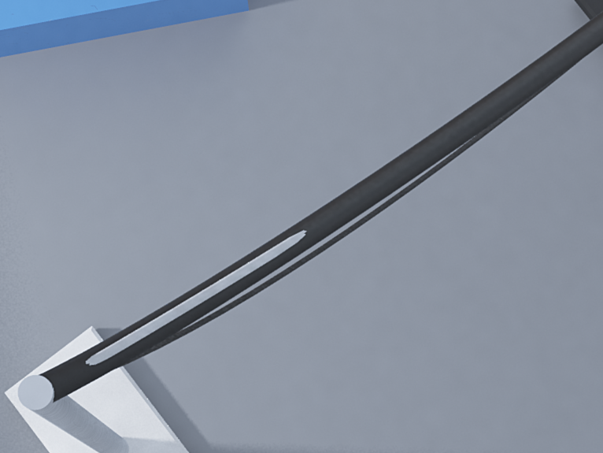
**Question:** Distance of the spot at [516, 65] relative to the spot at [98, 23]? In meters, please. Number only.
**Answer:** 0.24

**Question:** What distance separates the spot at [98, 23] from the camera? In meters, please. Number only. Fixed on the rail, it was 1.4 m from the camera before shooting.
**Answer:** 1.4

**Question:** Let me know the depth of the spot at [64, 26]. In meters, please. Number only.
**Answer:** 1.39

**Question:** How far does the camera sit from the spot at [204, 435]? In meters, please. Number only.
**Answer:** 1.41

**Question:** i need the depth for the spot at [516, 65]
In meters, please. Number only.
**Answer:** 1.43

